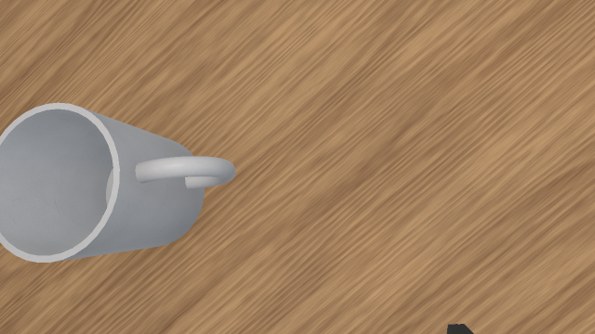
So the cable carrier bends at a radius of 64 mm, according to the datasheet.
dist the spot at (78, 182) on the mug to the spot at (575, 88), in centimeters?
around 29.3 cm

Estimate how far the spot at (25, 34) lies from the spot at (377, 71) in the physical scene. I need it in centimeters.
around 26.8 cm

